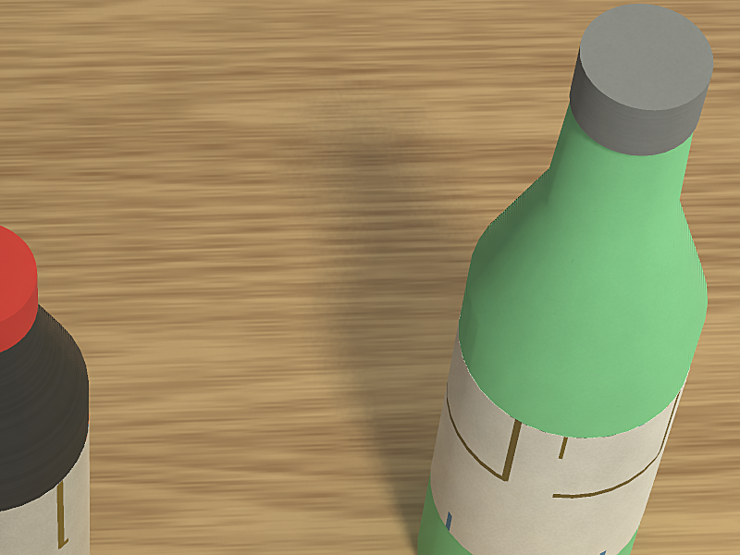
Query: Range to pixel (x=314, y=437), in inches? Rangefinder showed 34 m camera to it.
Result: 34 m can't be right. It looks like about 33.6 inches.
